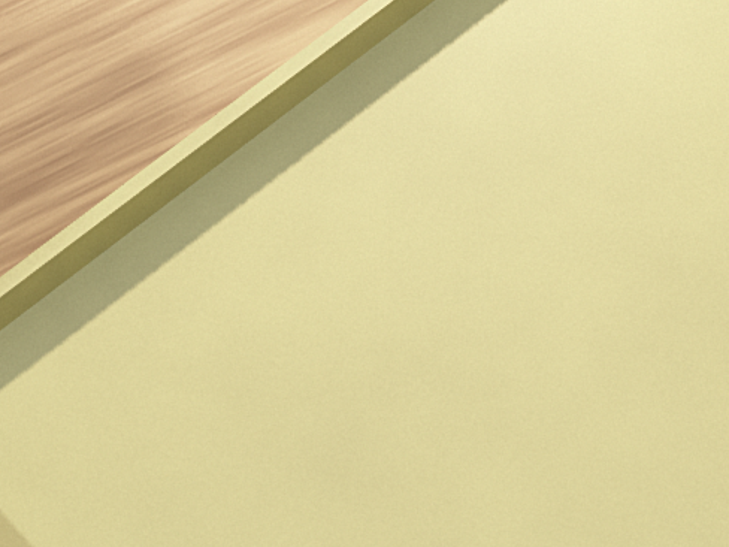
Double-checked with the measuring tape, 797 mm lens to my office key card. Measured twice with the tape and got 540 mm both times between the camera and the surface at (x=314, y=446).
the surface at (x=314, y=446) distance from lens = 540 mm
